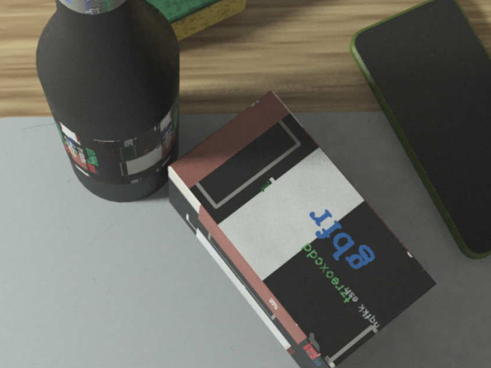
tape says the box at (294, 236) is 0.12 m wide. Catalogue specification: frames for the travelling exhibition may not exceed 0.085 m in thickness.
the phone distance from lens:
0.546 m
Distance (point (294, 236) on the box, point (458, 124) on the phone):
0.144 m
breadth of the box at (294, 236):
0.12 m
